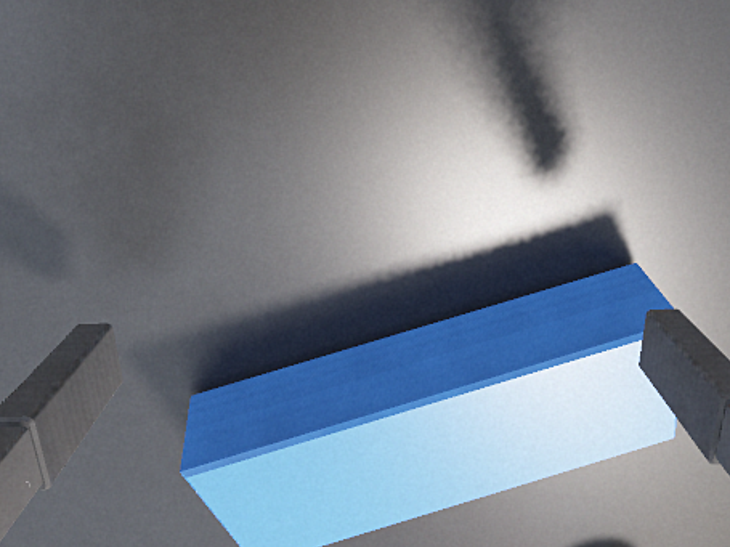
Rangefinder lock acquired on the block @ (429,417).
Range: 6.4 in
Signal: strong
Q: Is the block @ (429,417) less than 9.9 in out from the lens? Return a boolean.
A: true
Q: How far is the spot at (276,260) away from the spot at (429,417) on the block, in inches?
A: 2.3
